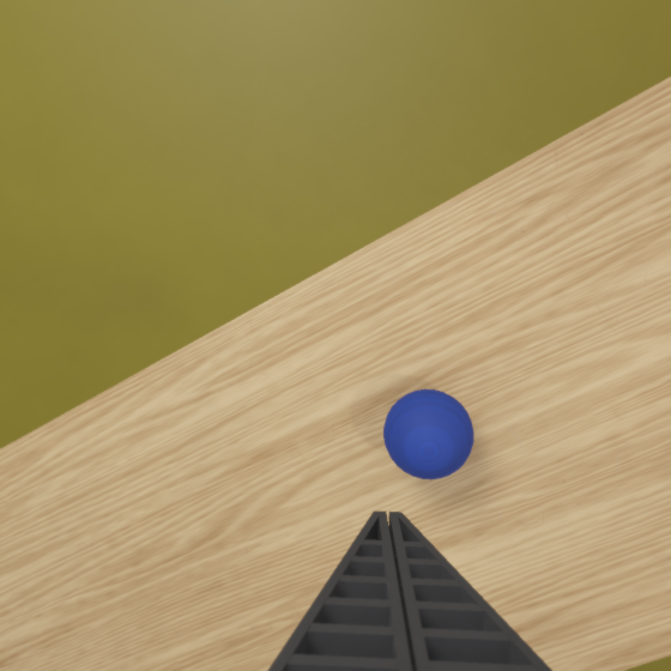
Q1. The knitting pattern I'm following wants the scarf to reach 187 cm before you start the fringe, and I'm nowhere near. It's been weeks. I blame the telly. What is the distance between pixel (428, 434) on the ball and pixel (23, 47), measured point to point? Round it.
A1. 28 cm

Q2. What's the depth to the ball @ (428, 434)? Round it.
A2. 24 cm

